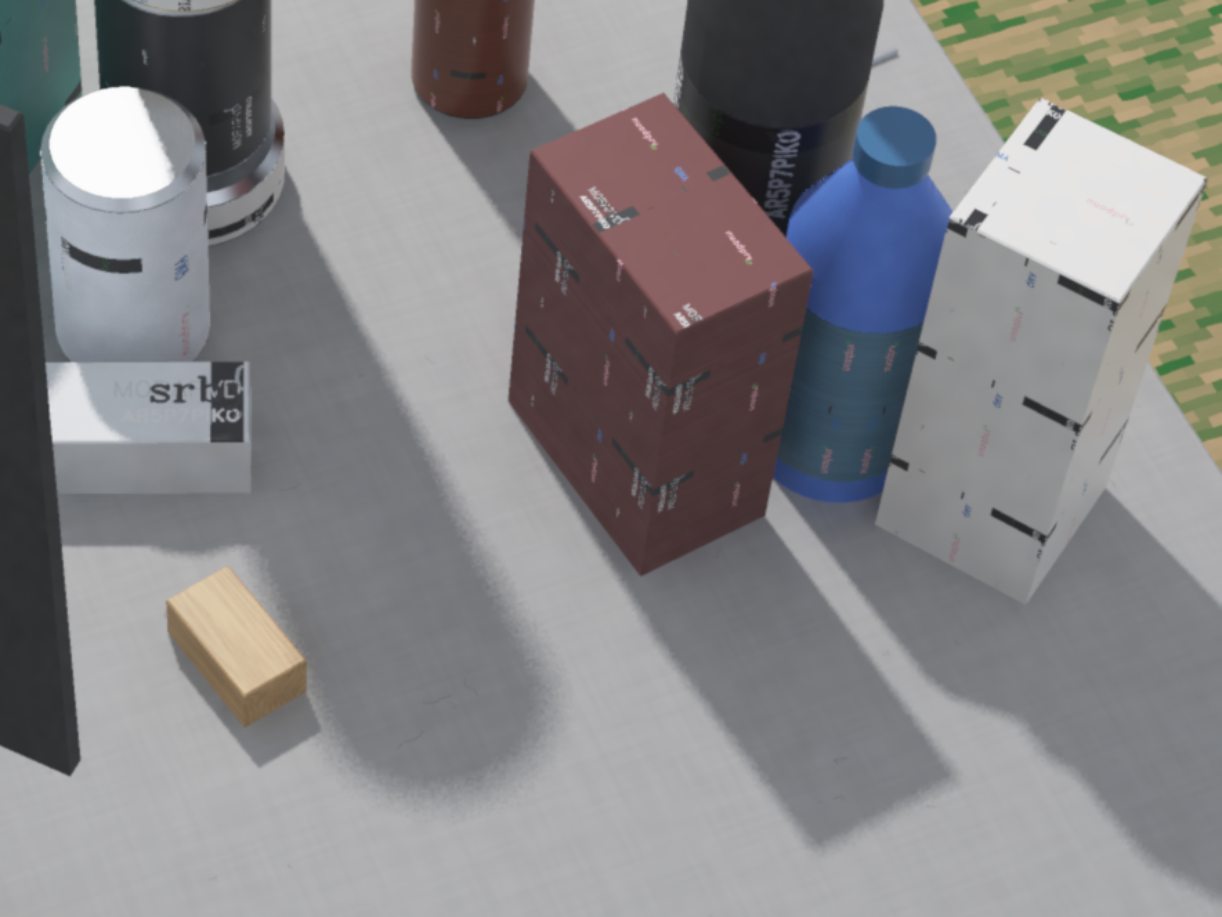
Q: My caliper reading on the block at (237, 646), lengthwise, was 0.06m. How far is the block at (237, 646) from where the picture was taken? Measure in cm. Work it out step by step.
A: True span = 6.0 cm, as given
Opposite edges: (189, 587), (284, 705)
Span in the image = sqrt((284 - 189)^2 + (705 - 587)^2) = 151 px
Focal length ≈ 3500 px
Depth = focal length * true span / span in the image = 3500 * 6.0 / 151 = 139.1 cm
